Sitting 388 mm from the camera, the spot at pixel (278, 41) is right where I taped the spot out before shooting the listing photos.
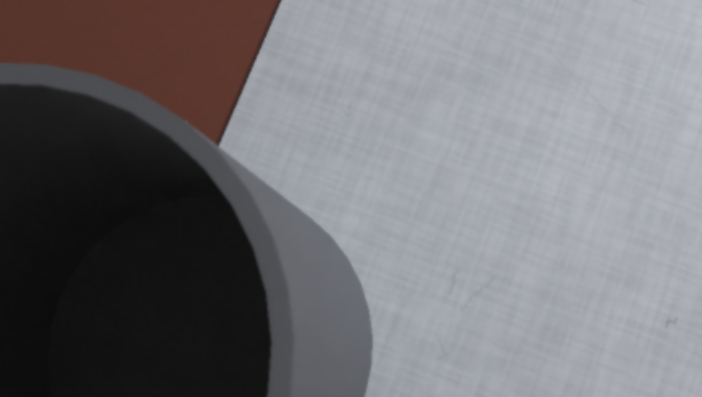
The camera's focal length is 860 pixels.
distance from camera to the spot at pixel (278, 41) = 388 mm
